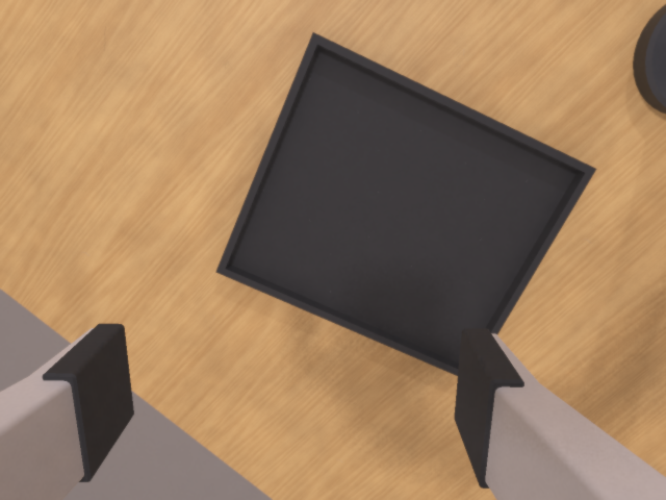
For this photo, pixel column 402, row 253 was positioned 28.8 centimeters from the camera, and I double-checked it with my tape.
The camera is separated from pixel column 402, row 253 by 28.8 centimeters.
